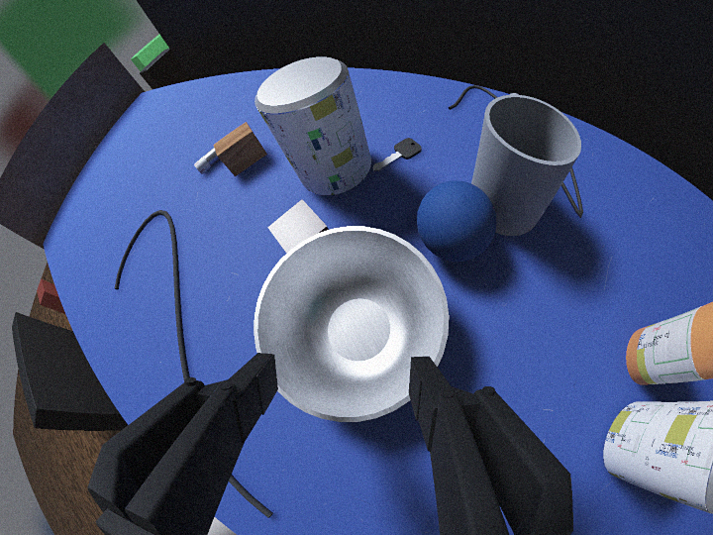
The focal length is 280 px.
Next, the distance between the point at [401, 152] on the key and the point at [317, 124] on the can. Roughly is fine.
0.11 meters
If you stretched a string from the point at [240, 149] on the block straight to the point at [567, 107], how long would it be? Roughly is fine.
0.56 meters
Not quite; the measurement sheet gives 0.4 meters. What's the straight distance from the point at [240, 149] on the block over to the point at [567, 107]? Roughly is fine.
0.4 meters
